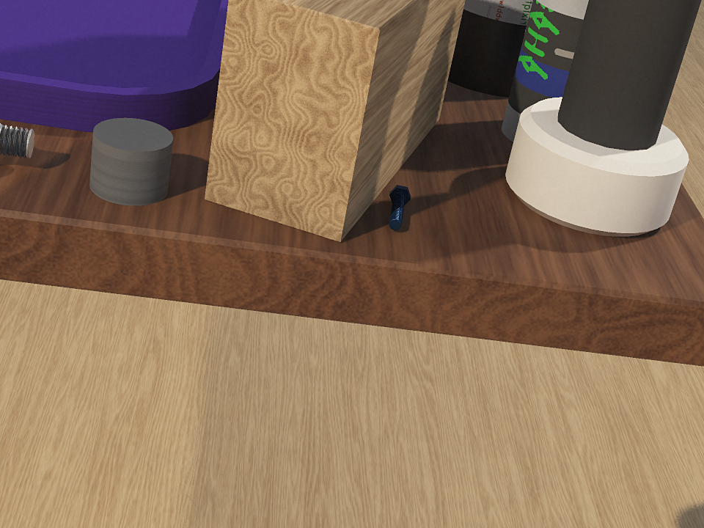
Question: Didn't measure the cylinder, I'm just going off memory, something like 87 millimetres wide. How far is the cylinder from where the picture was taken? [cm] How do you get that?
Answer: True span ≈ 2.9 cm
Edges: (92, 158), (169, 165)
Apparent span = √((169 - 92)² + (165 - 158)²) = 77 px
Focal length ≈ 1190 px
Distance = focal length × true span / apparent span = 1190 × 2.9 / 77 = 44.8 cm
